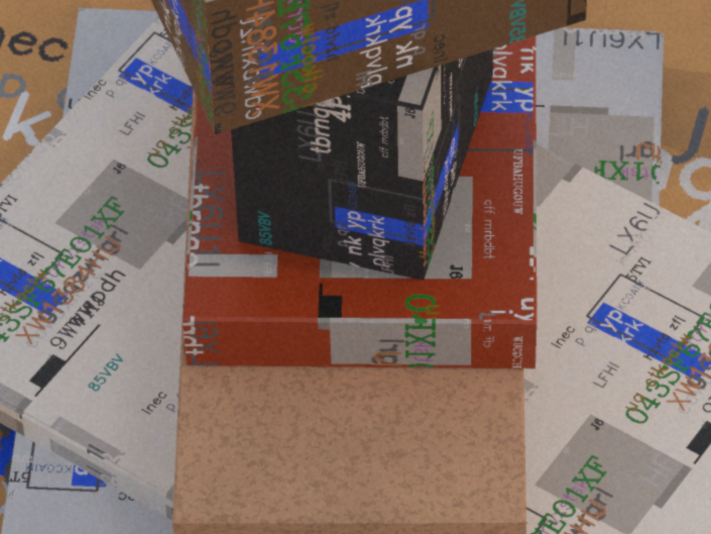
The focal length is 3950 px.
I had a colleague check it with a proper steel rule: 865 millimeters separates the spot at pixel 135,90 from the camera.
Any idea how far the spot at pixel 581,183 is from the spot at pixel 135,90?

100 millimeters

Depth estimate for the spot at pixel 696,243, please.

836 millimeters

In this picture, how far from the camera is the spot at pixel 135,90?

865 millimeters

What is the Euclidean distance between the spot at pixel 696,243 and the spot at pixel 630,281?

17 millimeters

